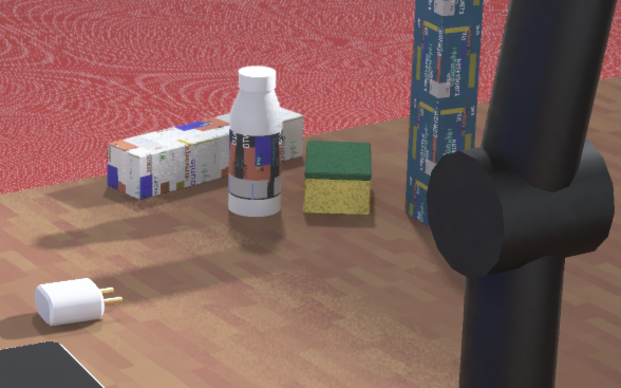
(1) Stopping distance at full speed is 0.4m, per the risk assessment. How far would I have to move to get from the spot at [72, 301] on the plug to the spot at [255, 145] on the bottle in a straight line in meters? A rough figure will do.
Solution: 0.27m
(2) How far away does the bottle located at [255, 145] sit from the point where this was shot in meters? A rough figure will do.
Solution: 1.66m
